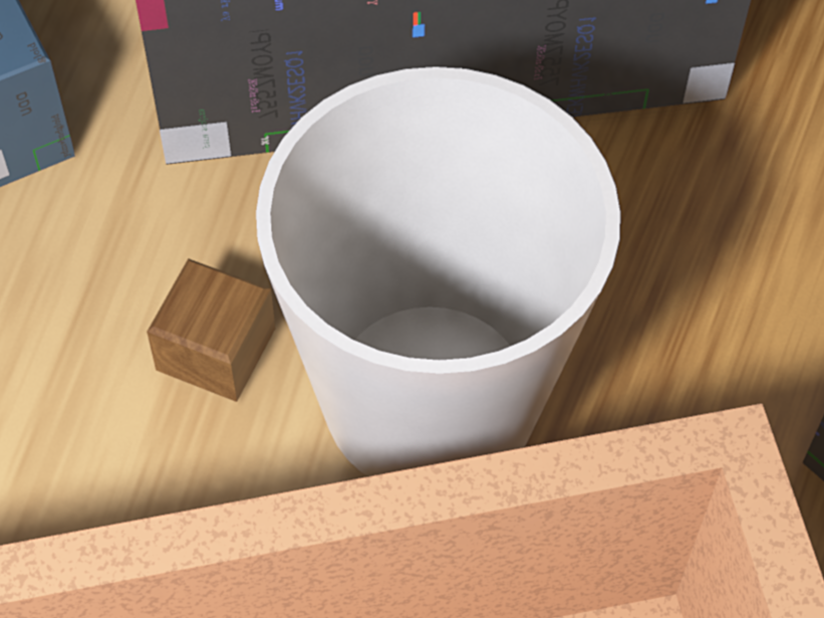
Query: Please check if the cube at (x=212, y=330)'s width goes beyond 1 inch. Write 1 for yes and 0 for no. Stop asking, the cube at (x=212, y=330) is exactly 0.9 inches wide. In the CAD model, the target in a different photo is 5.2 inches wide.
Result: 0.
